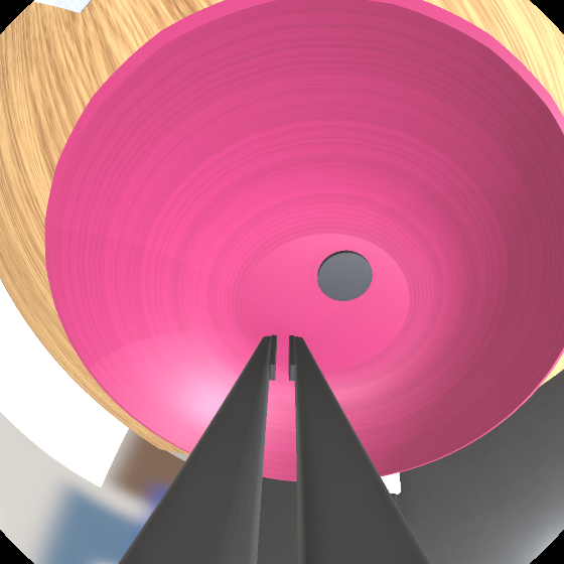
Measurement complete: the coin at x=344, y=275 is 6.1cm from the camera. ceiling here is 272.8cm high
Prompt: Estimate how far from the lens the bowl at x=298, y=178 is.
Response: about 4.6cm

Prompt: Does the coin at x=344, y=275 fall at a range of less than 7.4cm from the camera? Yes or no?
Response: yes

